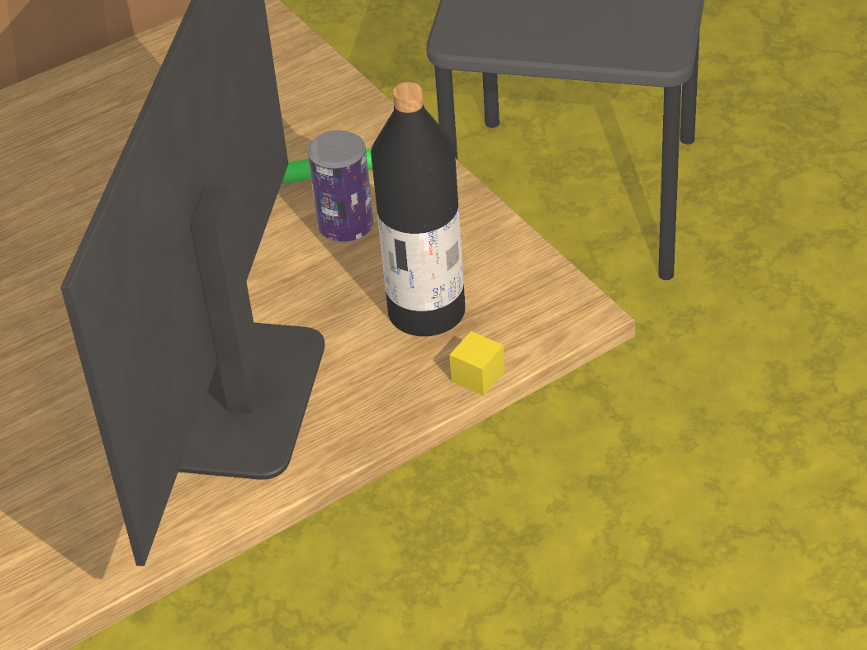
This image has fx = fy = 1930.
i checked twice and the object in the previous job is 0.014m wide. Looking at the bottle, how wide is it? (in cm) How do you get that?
Depth ≈ 204.9 cm
Edge pixels: (377, 212), (459, 205)
Size in the image = sqrt((459 - 377)^2 + (212 - 205)^2) = 82 px
Actual size = depth * size in the image / focal length = 204.9 * 82 / 1930 = 8.7 cm
